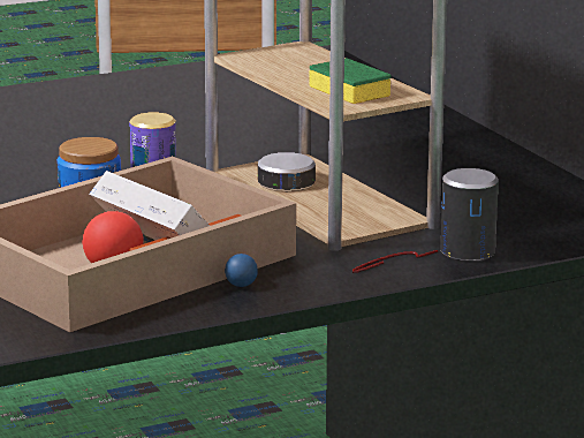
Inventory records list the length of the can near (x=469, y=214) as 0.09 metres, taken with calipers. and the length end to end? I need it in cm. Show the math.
Real size = 9.0 cm (as stated)
There's nothing to calculate: the length is 9.0 cm.
